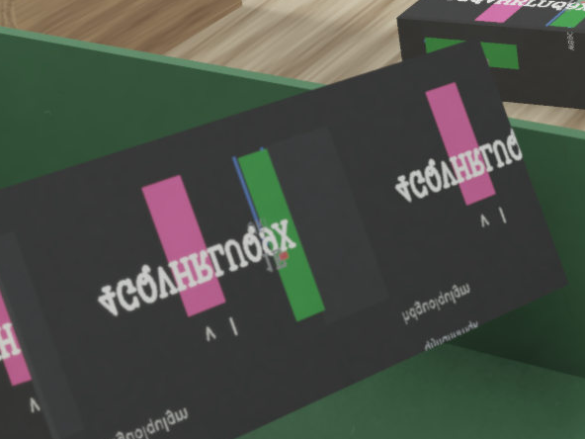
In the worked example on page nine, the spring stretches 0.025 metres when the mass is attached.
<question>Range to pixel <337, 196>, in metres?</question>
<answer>0.547</answer>
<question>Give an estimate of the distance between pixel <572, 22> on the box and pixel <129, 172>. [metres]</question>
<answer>0.357</answer>
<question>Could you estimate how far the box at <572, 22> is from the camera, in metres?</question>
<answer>0.835</answer>
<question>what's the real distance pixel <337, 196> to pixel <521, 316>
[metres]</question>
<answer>0.144</answer>
